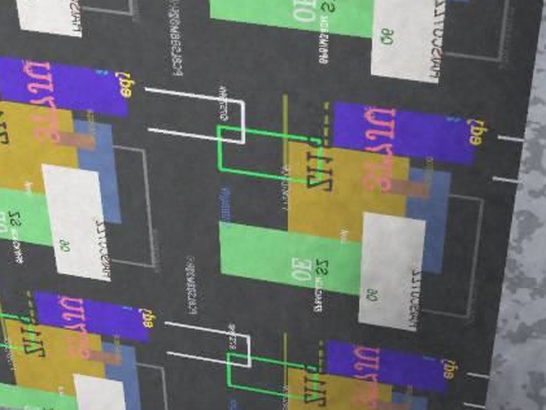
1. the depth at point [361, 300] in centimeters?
It's roughly 43.5 cm from the lens.
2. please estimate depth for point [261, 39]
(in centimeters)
Its depth is about 37.6 cm.
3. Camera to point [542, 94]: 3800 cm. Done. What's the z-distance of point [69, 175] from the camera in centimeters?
About 42.6 cm.
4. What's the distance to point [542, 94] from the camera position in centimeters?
About 63.5 cm, going by the photo. Is 3800 cm a typo?
